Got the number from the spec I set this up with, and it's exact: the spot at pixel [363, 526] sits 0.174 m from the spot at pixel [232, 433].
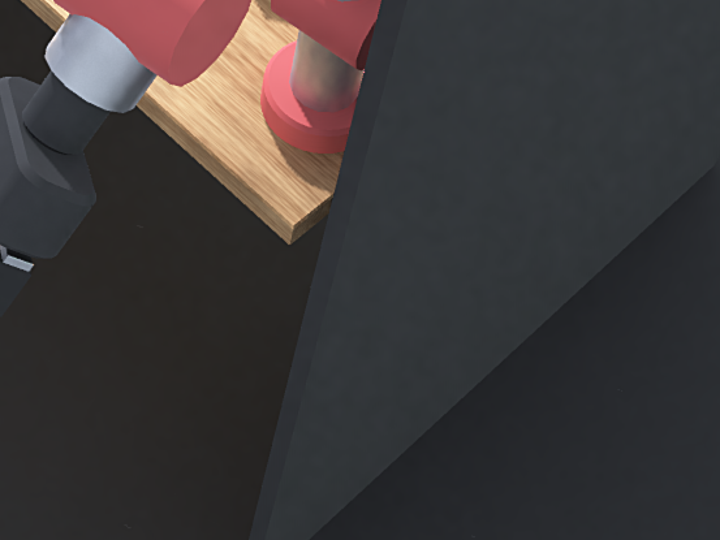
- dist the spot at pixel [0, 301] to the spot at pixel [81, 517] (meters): 1.022
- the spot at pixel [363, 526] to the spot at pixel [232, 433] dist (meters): 0.174
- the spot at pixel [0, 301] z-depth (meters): 1.047
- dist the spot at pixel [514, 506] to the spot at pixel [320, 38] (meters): 0.845
